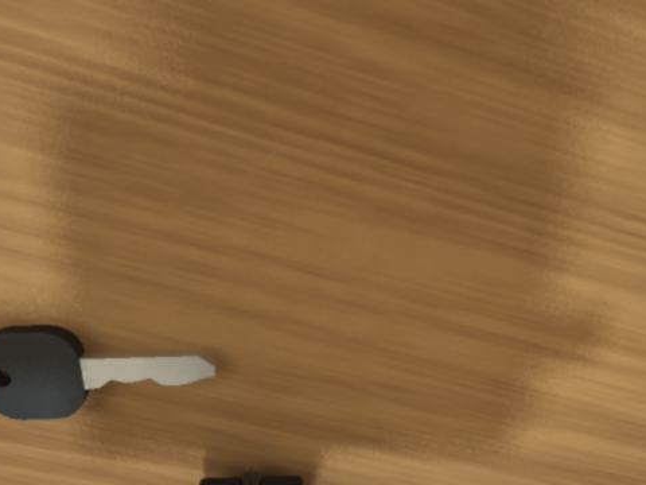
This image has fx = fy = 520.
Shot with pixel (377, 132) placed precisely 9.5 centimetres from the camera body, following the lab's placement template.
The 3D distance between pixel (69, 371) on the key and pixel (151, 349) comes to 1.6 centimetres.
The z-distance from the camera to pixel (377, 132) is 9.5 centimetres.
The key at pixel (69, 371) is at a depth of 10.3 centimetres.
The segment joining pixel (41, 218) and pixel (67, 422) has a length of 4.6 centimetres.
